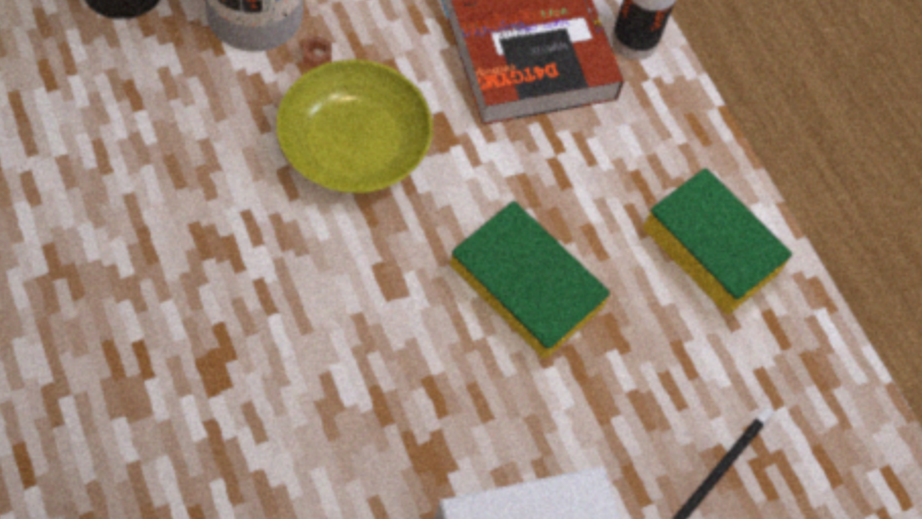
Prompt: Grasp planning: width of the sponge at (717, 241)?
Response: about 76 mm

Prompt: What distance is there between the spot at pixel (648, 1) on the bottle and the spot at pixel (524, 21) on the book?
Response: about 117 mm

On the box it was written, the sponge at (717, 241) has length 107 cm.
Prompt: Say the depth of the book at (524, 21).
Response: about 1277 mm

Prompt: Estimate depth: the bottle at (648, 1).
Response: about 1228 mm

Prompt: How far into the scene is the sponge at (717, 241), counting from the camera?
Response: about 1170 mm

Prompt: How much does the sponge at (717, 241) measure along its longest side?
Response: I think there's been a mix-up: it looks like 107 mm, not 107 cm.

